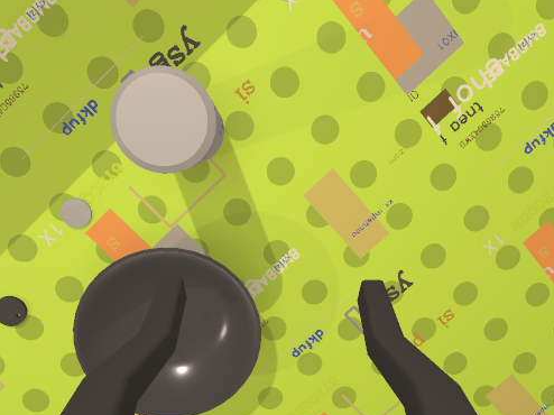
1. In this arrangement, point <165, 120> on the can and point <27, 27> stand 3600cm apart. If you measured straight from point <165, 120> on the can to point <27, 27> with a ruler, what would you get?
I think there's been a mix-up: it looks like 20cm, not 3600cm.
